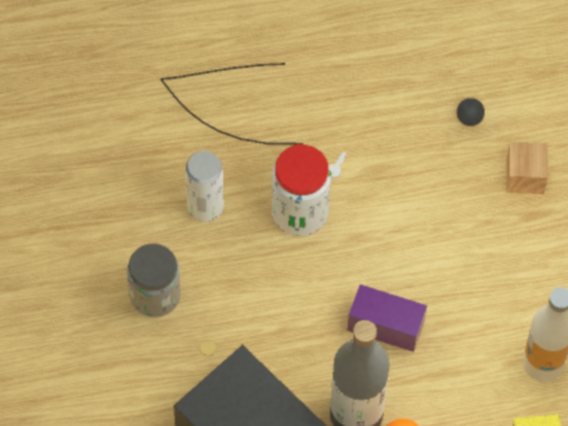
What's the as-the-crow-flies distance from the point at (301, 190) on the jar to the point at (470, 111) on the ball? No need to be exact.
Around 33 cm, point to point.

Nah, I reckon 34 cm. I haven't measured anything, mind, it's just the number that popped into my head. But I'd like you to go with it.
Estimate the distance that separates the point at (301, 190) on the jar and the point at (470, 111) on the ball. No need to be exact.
Close to 33 cm.

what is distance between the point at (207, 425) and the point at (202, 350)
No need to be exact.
~17 cm

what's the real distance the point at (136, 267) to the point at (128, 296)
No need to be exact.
About 11 cm, straight-line.

